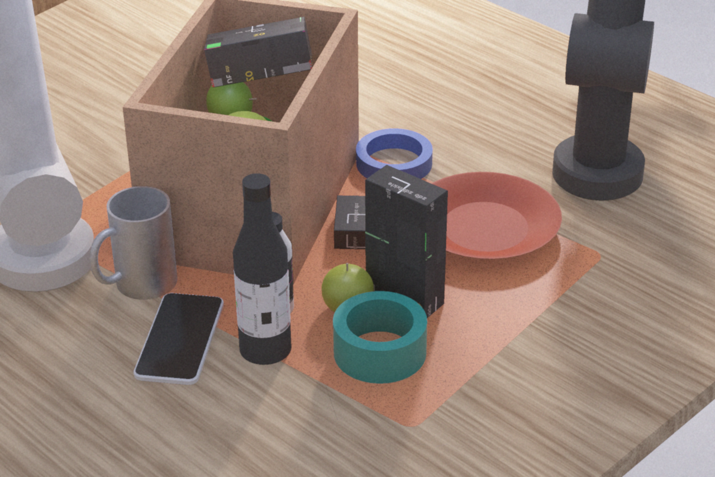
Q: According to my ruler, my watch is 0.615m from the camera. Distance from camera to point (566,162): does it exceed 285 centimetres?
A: no
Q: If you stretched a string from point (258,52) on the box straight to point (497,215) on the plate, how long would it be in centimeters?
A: 37 centimetres
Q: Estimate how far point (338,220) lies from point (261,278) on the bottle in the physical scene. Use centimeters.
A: 27 centimetres
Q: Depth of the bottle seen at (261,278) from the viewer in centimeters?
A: 167 centimetres
